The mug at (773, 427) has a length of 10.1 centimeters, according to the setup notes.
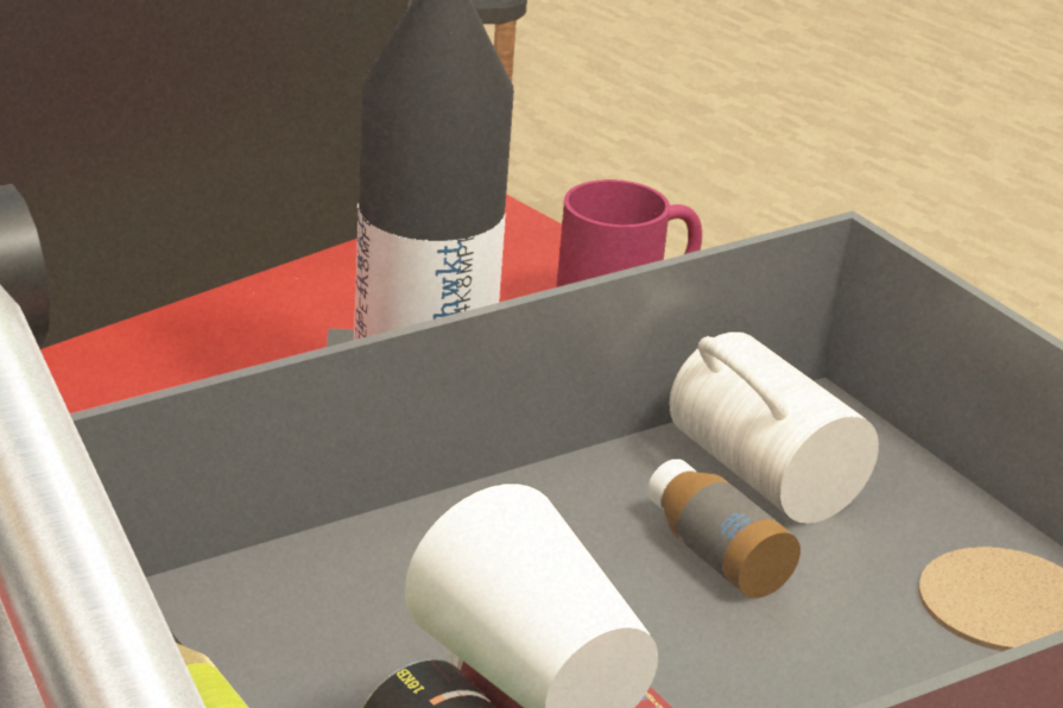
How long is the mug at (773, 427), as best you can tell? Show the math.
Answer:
True size = 10.1 cm (given)
Answer: 10.1 cm
